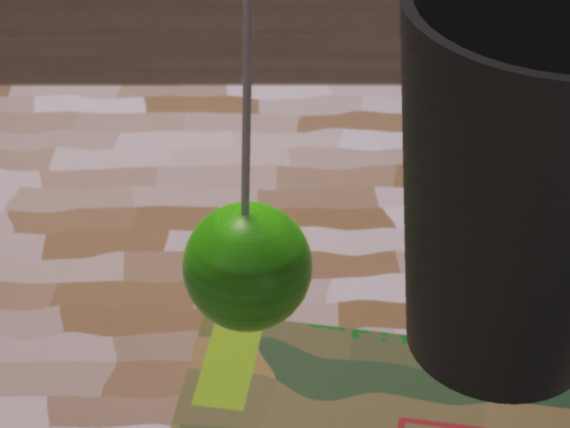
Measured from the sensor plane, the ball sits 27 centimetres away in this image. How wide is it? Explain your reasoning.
Depth ~ 27.0 cm (from the question)
Edge pixels: (182, 266), (312, 266)
Span in pixels = 312 - 182 = 130 px
Focal length ~ 1170 px
True span = depth * span in pixels / focal length = 27.0 * 130 / 1170 = 3.0 cm
